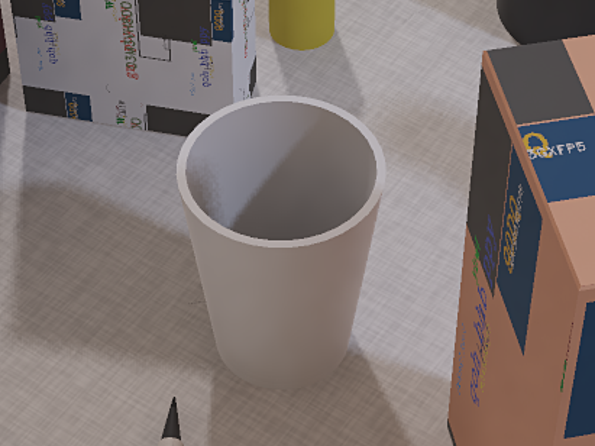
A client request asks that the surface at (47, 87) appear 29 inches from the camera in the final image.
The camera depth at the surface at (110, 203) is 29.3 inches.
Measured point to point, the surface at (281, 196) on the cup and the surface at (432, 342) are 3 inches apart.
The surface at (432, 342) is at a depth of 27.6 inches.
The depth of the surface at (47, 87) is 30.1 inches.
